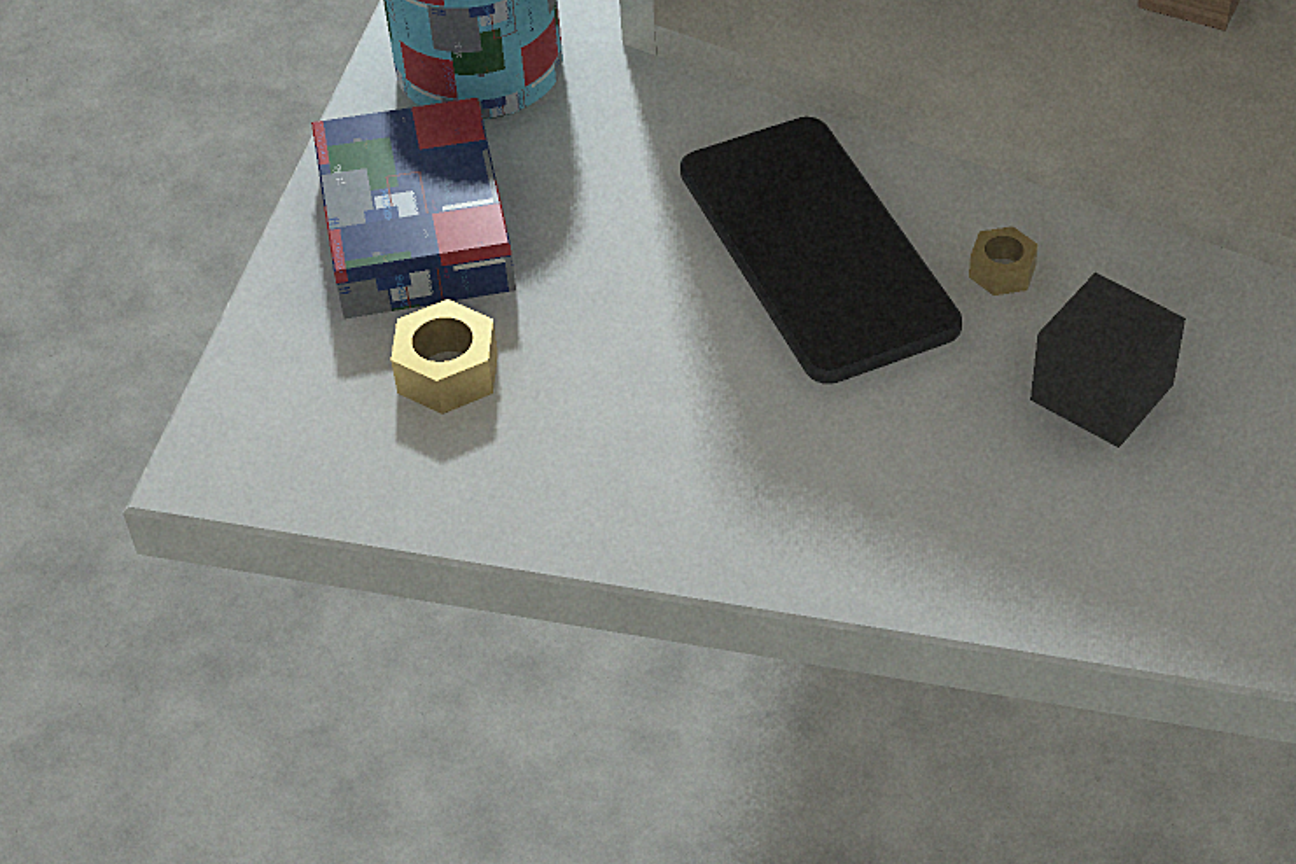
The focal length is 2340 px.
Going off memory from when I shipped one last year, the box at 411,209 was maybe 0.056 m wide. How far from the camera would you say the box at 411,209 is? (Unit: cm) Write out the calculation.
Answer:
Physical span ≈ 7.1 cm
Endpoints: (327, 220), (499, 194)
Span in pixels = √((499 − 327)² + (220 − 194)²) = 174 px
Depth = focal length × physical span ÷ span in pixels = 2340 × 7.1 ÷ 174 = 95.5 cm
